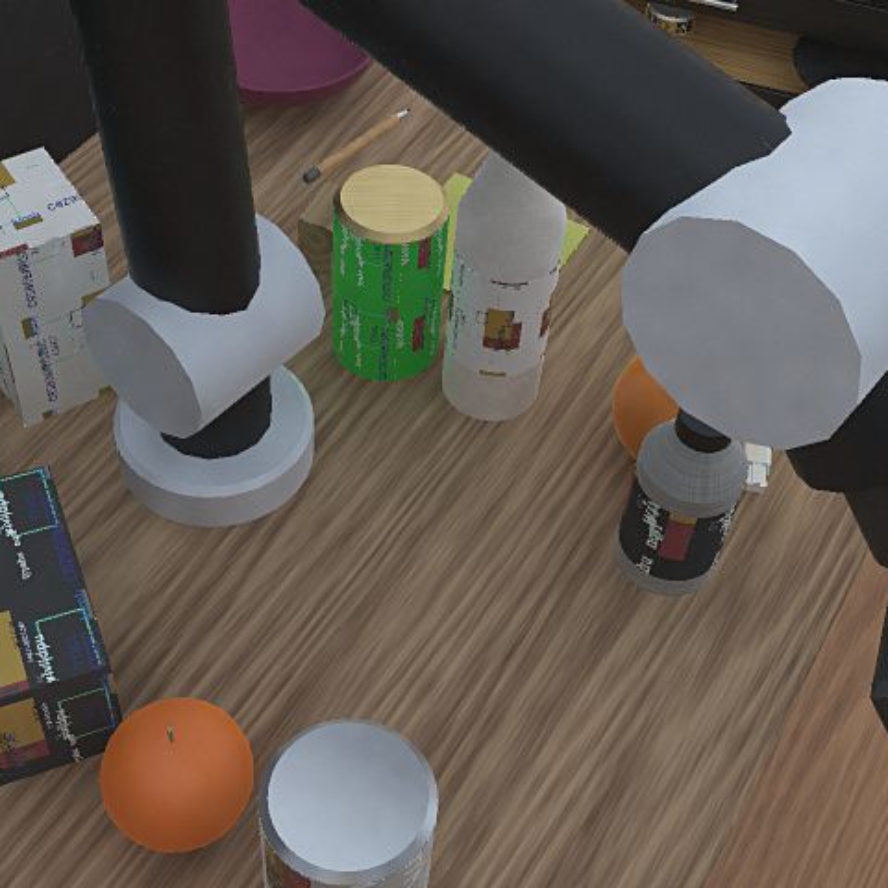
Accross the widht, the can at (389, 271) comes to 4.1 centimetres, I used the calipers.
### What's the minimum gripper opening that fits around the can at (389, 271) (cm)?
4.1 centimetres

